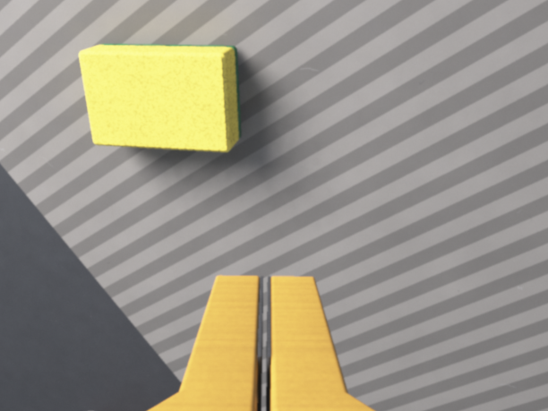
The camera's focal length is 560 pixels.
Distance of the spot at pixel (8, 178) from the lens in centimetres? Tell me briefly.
It's roughly 159.5 cm from the lens.
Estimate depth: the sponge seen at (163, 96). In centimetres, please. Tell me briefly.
36.8 cm from the camera.
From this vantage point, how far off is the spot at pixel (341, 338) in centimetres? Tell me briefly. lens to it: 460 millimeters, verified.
The stated value is 46 cm.
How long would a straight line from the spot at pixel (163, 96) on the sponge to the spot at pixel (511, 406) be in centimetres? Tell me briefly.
It comes to 36.6 cm.
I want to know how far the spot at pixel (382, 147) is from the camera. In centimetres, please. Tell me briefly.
The depth is 38.4 cm.
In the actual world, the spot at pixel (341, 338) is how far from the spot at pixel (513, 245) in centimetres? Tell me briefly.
I get 15.5 cm.
